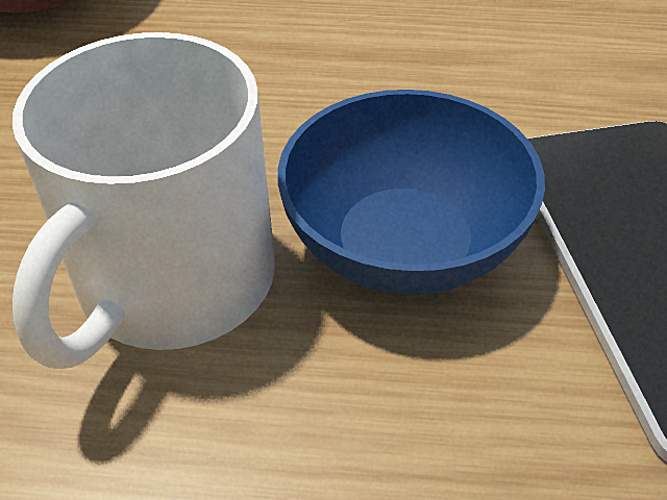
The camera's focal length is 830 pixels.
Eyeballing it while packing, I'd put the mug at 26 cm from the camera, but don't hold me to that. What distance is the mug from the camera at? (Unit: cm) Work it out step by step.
True size ≈ 7.3 cm
Edge pixels: (41, 207), (266, 184)
Size in pixels = sqrt((266 - 41)^2 + (207 - 184)^2) = 226 px
Distance from the camera = focal length * true size / size in pixels = 830 * 7.3 / 226 = 26.8 cm
